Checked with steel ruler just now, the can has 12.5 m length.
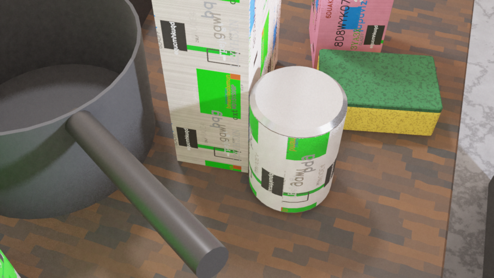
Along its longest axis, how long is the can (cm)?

Roughly 12.5 cm. The 12.5 m figure must have the wrong number or unit.

